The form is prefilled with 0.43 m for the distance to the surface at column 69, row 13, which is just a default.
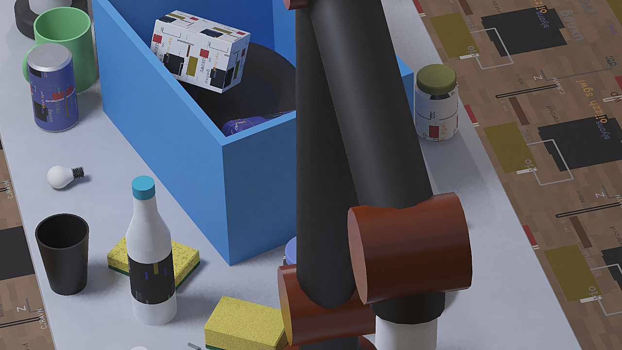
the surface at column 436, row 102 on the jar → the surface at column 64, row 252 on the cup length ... 0.6 m
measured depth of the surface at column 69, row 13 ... 3.81 m
